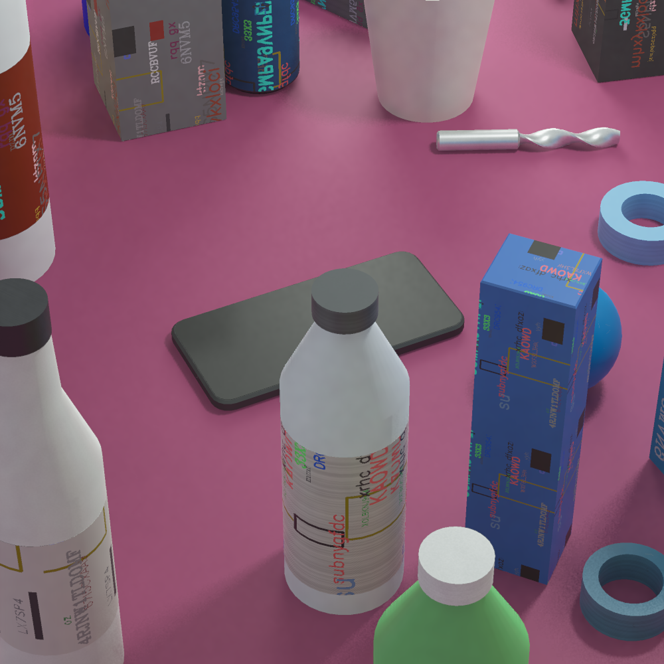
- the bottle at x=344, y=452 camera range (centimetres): 94
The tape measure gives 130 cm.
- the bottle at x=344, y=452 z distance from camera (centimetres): 130
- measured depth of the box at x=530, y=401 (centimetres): 132
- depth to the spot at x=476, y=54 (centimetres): 179
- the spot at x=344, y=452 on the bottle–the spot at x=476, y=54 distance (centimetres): 60
